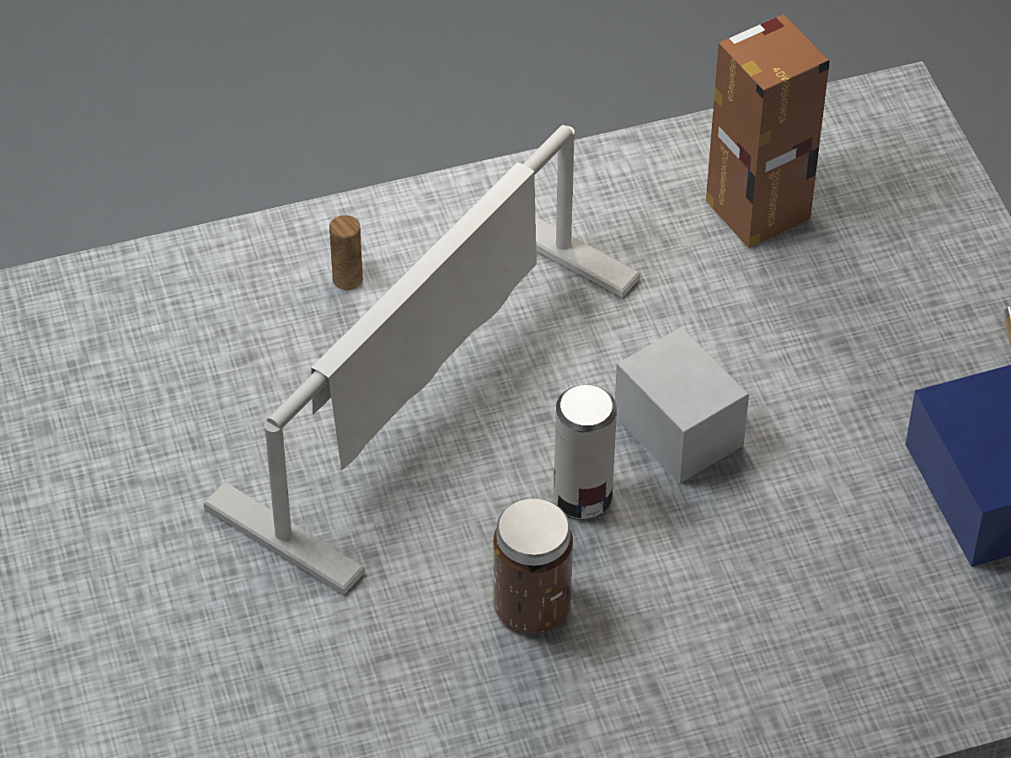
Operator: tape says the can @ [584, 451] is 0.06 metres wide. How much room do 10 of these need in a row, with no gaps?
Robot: 0.6 metres
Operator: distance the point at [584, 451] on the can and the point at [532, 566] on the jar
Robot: 0.15 metres
